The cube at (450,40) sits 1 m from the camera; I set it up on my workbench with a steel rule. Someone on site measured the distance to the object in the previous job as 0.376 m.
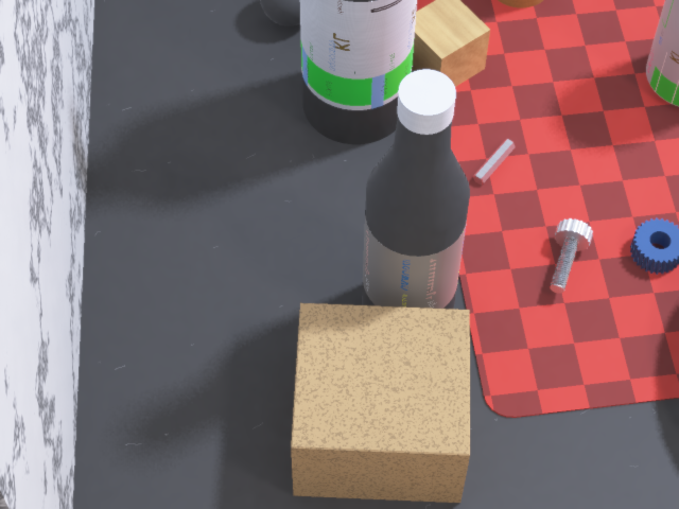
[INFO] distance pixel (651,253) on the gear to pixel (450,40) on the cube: 0.195 m.
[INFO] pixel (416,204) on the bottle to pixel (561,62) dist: 0.288 m.
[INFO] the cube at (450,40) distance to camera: 1 m.
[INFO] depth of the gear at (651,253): 0.946 m.
